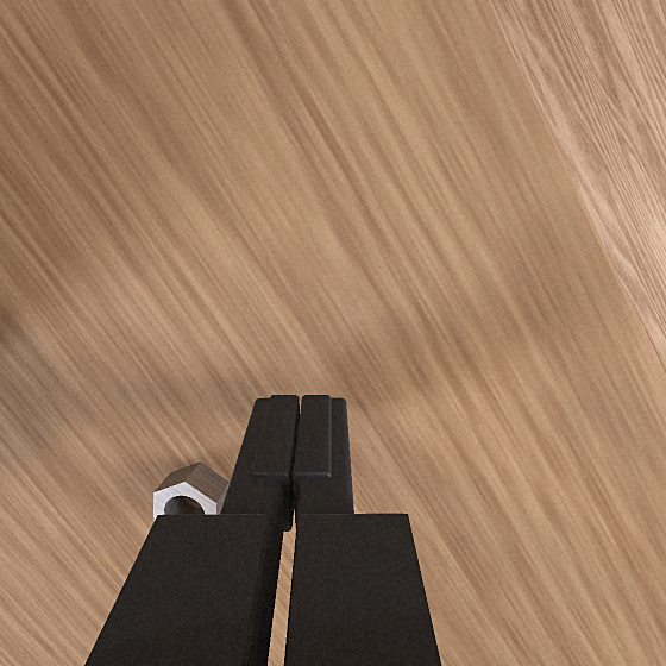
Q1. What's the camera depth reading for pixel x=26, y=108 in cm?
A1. About 13 cm.

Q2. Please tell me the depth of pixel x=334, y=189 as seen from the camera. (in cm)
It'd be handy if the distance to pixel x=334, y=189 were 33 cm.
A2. About 12.6 cm.

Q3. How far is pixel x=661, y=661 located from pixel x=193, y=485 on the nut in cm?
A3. About 20.8 cm.

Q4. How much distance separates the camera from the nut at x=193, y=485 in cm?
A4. About 14.6 cm.

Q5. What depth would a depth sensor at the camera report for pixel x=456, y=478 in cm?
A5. About 14.8 cm.

